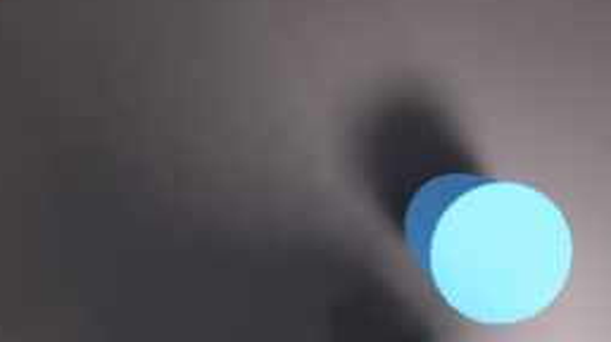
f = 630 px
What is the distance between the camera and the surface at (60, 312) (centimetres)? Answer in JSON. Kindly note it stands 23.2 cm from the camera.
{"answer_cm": 23.2}
